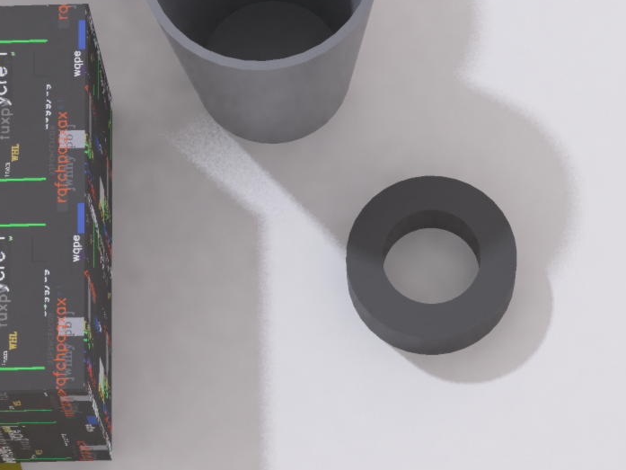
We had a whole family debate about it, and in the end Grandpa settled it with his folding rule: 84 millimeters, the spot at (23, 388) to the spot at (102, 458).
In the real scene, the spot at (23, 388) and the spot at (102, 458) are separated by 84 millimeters, point to point.
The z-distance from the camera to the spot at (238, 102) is 1010 millimeters.
